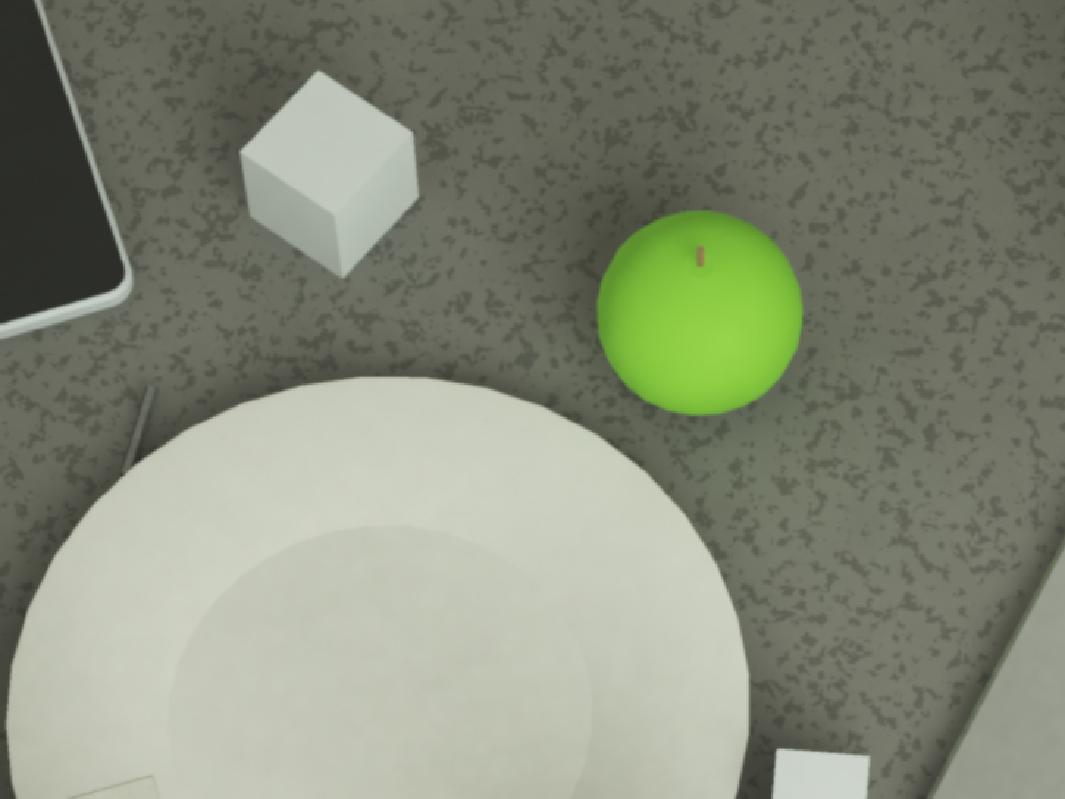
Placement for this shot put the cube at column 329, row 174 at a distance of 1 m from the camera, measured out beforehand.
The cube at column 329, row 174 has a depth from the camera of 1 m.
